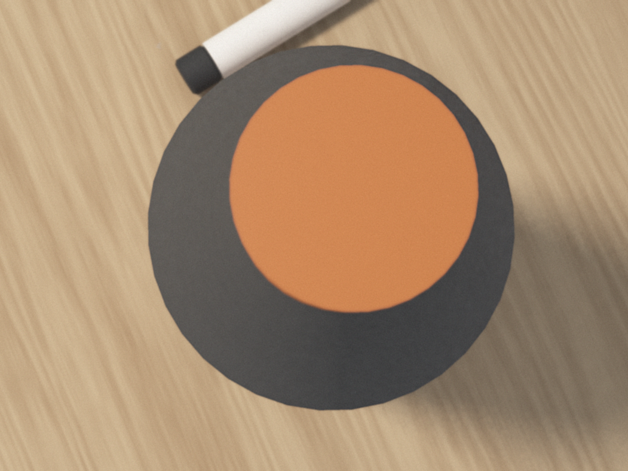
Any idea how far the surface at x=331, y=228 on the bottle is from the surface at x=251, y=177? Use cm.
About 1.1 centimetres, straight-line.
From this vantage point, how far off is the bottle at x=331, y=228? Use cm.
I'd estimate 11.8 centimetres.
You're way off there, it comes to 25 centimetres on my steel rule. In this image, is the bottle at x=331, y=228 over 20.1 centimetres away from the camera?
Yes.
